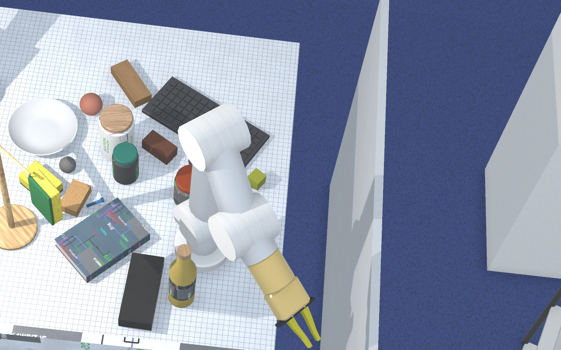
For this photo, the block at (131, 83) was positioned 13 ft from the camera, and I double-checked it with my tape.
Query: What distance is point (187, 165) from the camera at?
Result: 12.2 ft from the camera.
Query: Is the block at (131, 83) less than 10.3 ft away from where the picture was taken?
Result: no
